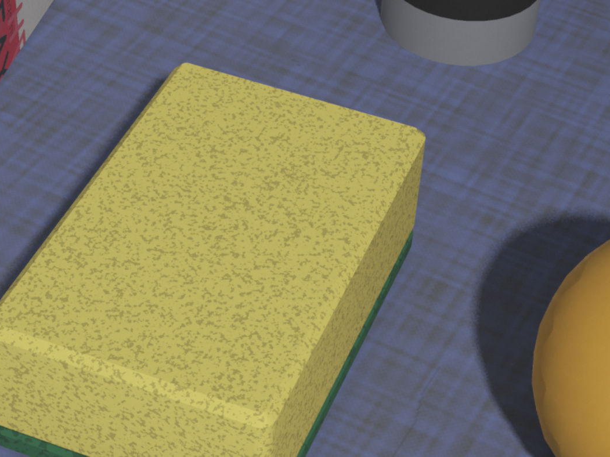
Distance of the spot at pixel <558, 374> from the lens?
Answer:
The depth is 0.311 metres.
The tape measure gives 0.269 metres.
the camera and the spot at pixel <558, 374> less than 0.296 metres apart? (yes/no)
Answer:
yes
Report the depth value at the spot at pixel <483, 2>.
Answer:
It's 0.371 metres away.
